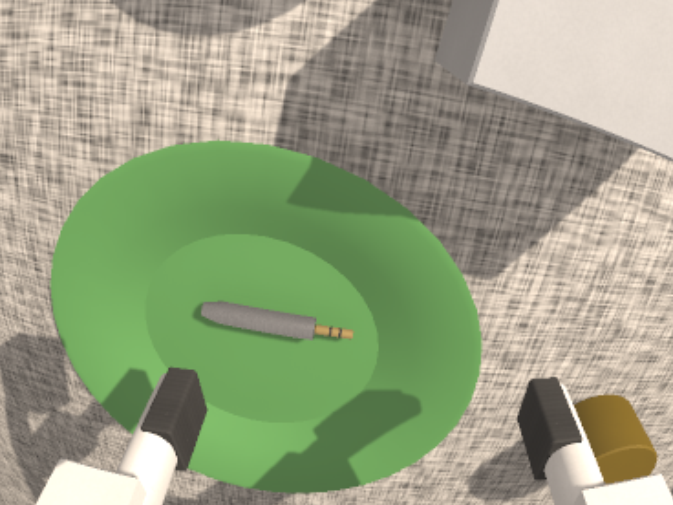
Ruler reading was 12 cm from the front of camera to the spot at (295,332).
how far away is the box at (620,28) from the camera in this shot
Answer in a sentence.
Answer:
The camera depth at the box at (620,28) is 5.2 cm.
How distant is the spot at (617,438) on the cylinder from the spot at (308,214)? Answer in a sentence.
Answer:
Between the spot at (617,438) on the cylinder and the spot at (308,214), the distance is 11.5 cm.
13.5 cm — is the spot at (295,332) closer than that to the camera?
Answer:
yes
